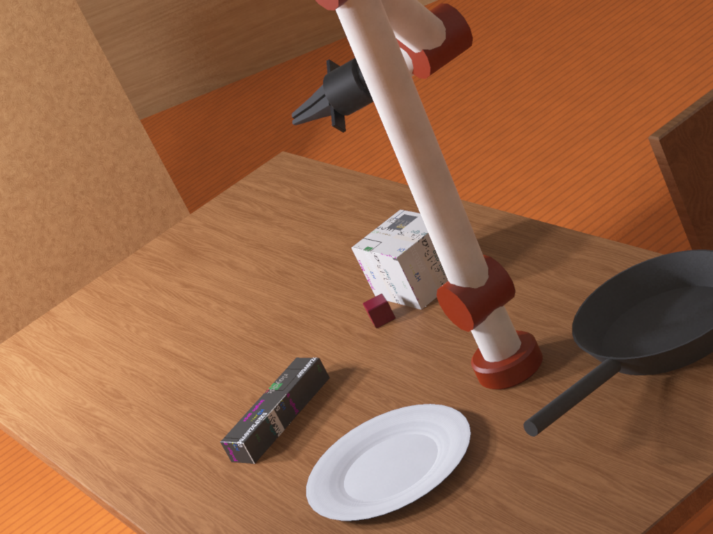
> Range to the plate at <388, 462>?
7.6 ft.
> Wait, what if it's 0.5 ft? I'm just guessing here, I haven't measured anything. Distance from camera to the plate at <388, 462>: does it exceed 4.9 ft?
Yep.
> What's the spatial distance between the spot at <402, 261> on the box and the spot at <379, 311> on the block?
0.3 ft.
